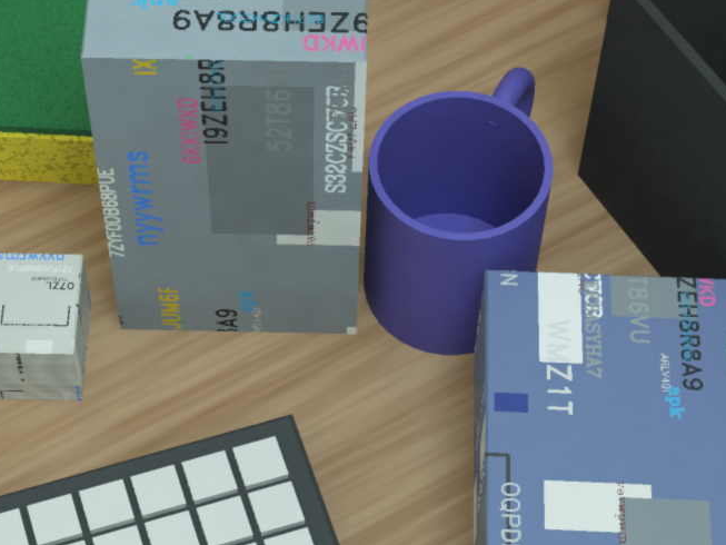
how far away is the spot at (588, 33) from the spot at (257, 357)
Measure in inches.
~8.2 in.
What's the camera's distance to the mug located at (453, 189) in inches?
~31.5 in.
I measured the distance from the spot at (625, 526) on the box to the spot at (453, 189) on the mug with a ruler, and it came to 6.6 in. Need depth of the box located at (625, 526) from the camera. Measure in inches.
~25.7 in.
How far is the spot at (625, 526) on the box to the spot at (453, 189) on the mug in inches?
6.6 in.
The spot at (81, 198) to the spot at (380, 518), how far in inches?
~6.9 in.
